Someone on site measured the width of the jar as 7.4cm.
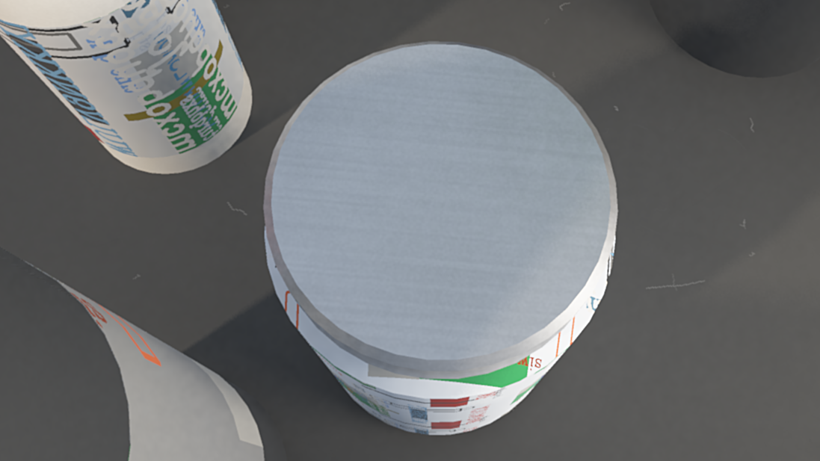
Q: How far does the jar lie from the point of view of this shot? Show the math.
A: Real size = 7.4 cm (as stated)
Endpoints: (309, 95), (564, 349)
Size in the image = √((564 − 309)² + (349 − 95)²) = 360 px
Focal length ≈ 800 px
Depth = focal length × real size ÷ size in the image = 800 × 7.4 ÷ 360 = 16.4 cm
